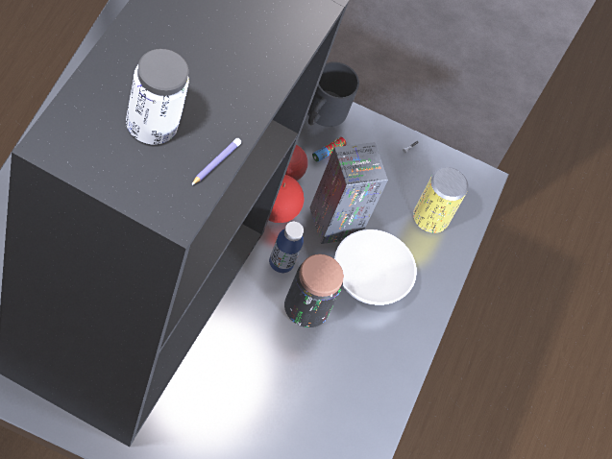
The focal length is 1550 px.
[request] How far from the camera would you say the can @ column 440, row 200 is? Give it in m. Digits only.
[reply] 2.62
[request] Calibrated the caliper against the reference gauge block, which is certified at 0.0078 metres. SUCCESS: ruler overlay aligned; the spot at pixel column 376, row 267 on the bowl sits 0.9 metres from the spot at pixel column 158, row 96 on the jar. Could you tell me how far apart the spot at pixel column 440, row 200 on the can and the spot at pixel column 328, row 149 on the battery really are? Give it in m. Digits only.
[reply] 0.24
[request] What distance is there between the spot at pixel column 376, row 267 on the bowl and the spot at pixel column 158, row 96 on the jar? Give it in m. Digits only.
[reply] 0.9
